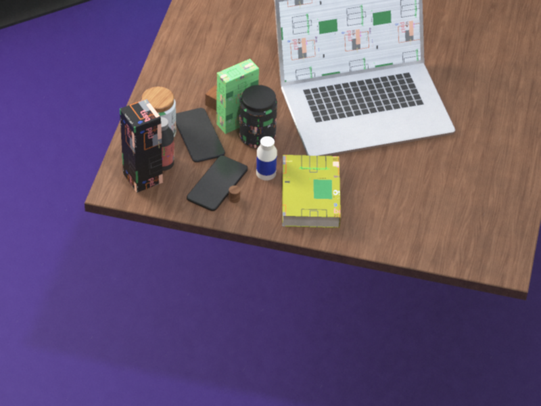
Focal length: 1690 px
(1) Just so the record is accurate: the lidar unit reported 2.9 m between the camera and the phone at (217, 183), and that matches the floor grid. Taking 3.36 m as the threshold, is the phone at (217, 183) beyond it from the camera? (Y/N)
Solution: N
